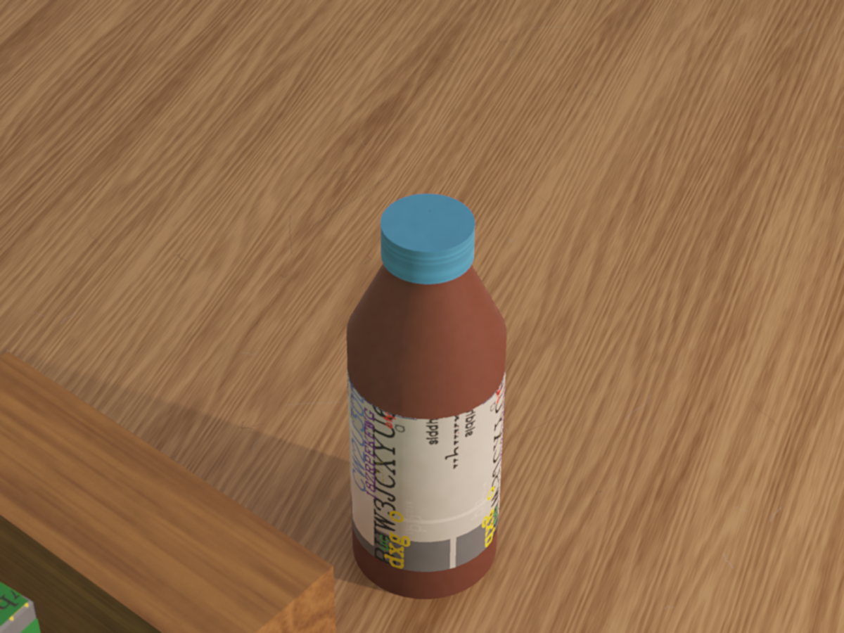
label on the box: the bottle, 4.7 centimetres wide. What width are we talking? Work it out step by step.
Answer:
Actual size = 4.7 cm (from the question)
No estimate is needed, so the answer is 4.7 cm.
